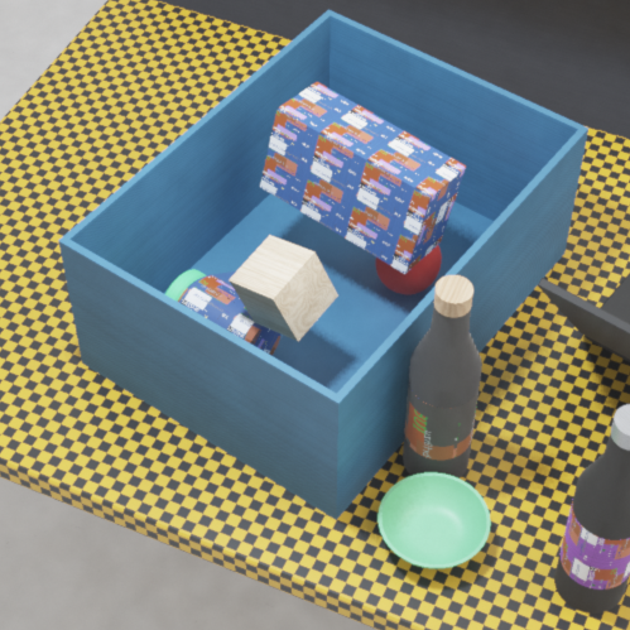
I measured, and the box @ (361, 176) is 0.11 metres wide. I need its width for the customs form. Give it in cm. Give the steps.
Real size = 11.0 cm, as given
Answer: 11.0 cm
